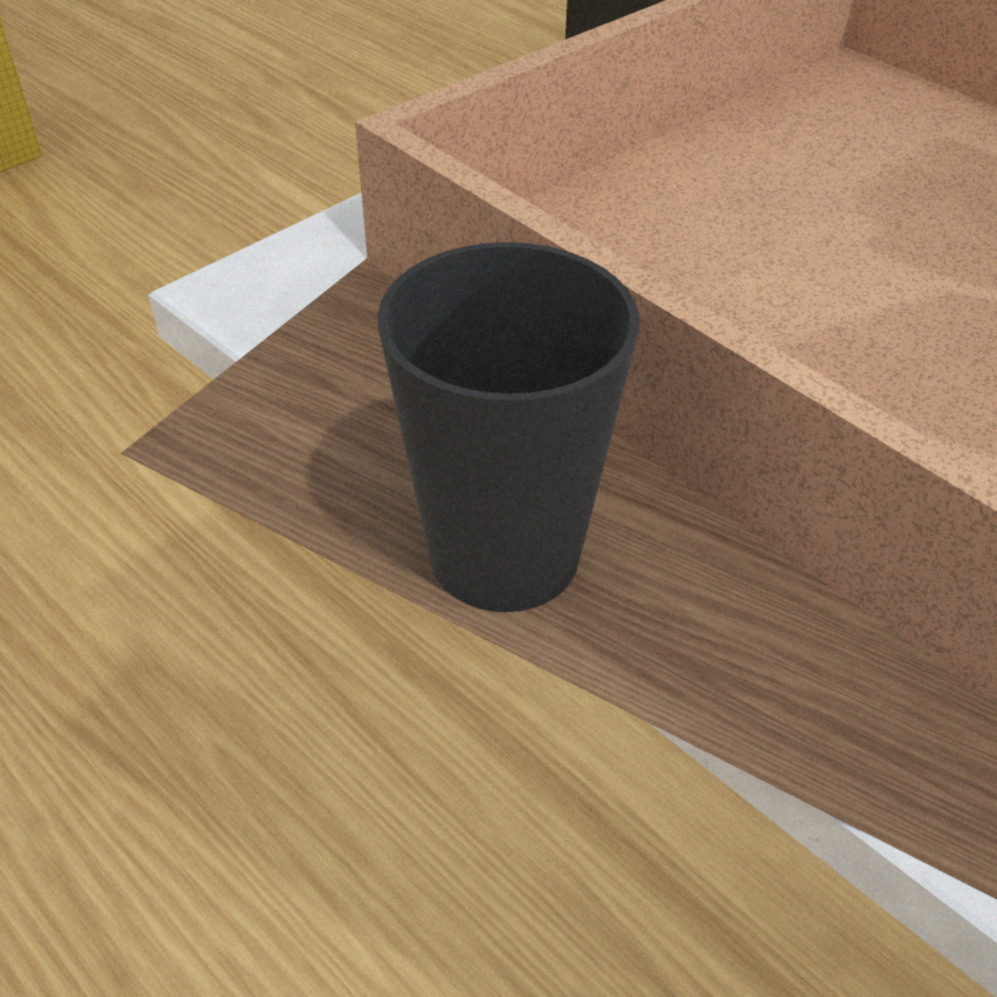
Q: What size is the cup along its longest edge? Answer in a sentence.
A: The longest visible dimension of the cup is 12.7 centimeters.
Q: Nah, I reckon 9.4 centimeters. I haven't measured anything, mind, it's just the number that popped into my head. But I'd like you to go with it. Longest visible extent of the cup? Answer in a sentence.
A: Along its longest axis, the cup measures 12.7 centimeters.
